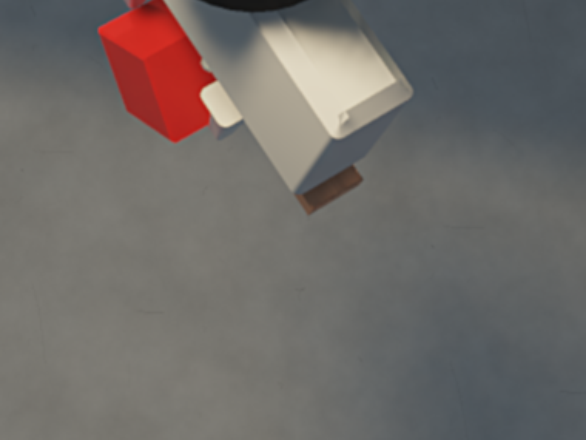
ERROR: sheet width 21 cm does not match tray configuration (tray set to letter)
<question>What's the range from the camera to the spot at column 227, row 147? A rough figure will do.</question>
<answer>144 cm</answer>
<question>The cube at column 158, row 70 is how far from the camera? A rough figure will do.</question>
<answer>55 cm</answer>
